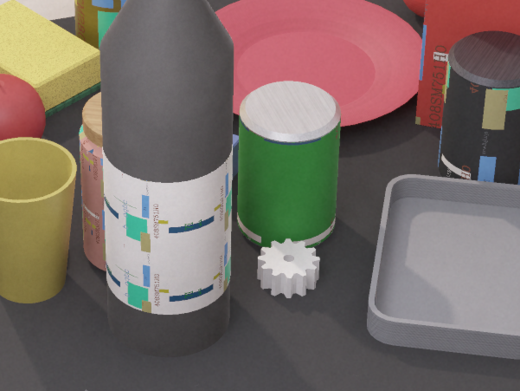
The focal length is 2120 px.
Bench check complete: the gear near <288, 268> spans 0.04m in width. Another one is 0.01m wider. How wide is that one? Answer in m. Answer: 0.05m
